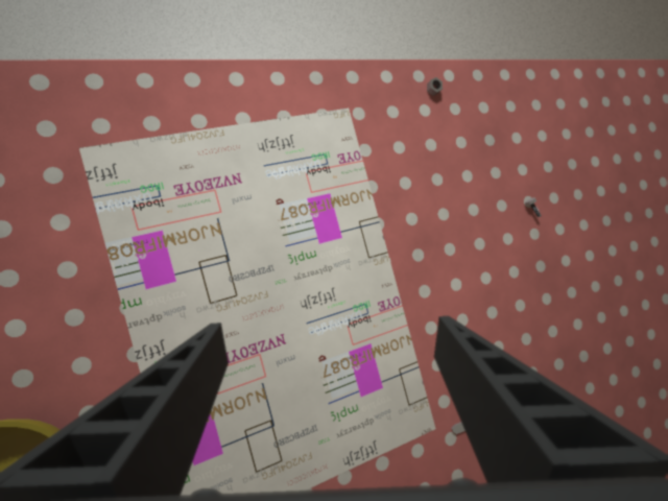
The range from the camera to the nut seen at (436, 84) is 285 millimeters.
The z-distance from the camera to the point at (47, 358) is 201 millimeters.
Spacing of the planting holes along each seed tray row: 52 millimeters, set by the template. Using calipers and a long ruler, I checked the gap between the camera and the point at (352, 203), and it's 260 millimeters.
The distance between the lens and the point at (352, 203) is 260 millimeters.
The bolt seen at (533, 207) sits 300 millimeters from the camera.
